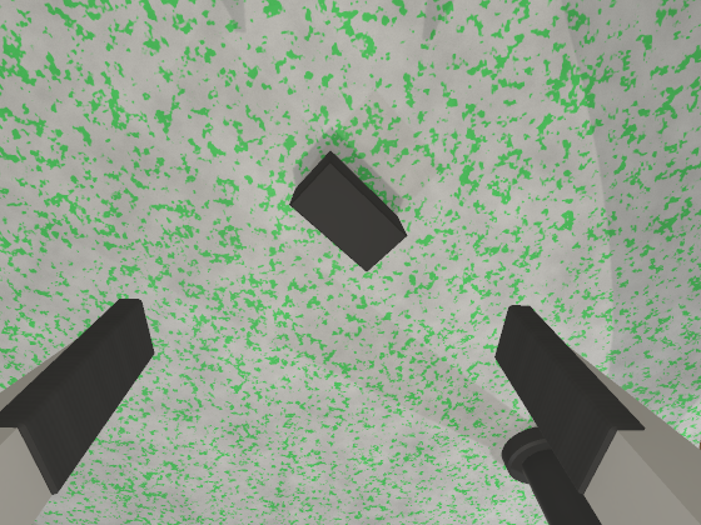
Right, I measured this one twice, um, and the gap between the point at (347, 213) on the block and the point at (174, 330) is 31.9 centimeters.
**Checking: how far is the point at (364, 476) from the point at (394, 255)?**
~45.6 centimeters

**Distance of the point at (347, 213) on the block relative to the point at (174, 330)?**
31.9 centimeters

